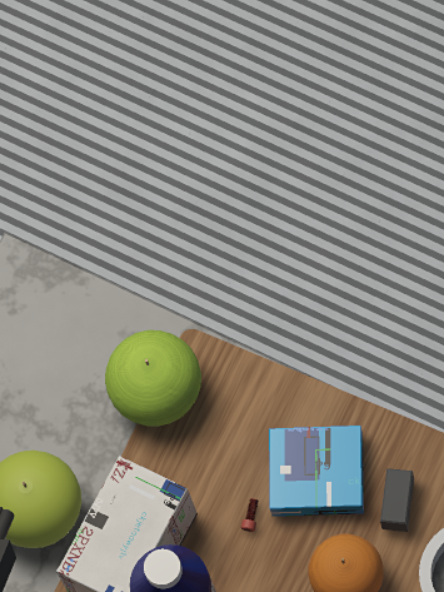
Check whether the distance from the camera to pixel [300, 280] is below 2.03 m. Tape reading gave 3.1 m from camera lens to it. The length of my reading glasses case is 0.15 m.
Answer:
no
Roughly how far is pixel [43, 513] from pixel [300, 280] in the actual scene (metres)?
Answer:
0.79 m
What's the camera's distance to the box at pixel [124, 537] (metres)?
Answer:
It's 2.33 m away.
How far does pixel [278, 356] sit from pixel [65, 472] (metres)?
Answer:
It comes to 0.73 m.
